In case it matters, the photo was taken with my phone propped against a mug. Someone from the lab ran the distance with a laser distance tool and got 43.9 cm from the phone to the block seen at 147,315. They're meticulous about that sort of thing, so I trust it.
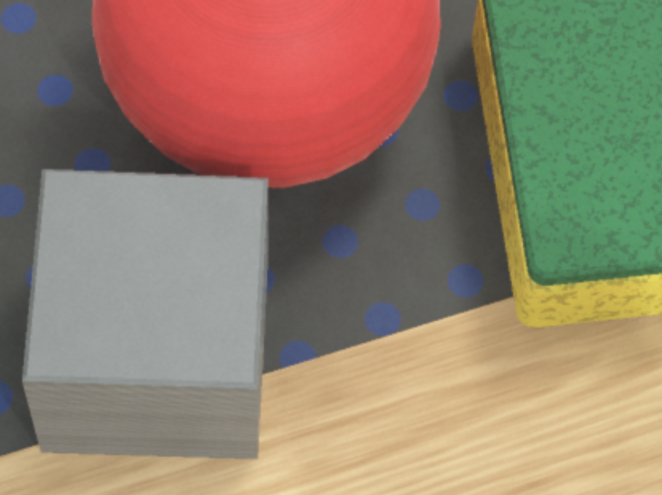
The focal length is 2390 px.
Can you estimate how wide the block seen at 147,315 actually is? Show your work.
Depth ≈ 43.9 cm (your figure)
Opposite edges: (30, 310), (265, 319)
Apparent span = √((265 − 30)² + (319 − 310)²) = 235 px
Real span = depth × apparent span ÷ focal length = 43.9 × 235 ÷ 2390 = 4.3 cm
